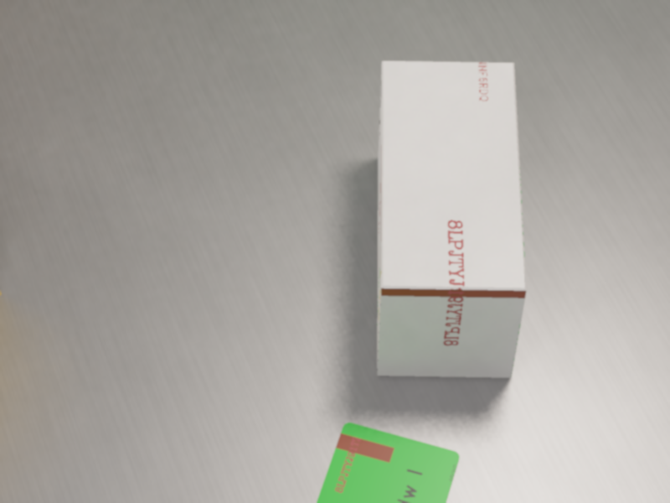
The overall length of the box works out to 14.4 centimeters.
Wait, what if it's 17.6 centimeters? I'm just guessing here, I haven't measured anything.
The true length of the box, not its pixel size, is 14.4 centimeters.
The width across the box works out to 6.2 centimeters.
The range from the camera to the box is 74.8 centimeters.
